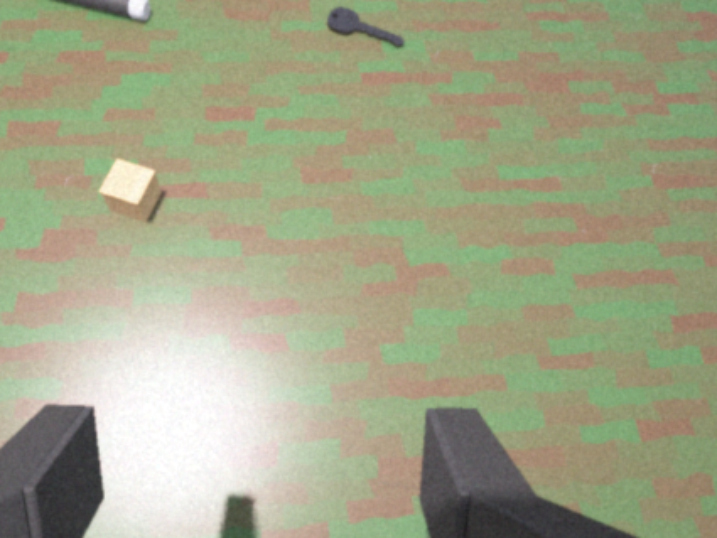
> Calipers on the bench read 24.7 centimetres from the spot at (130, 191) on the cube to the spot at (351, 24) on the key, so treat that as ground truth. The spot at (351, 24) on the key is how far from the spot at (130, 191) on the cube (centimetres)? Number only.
24.7
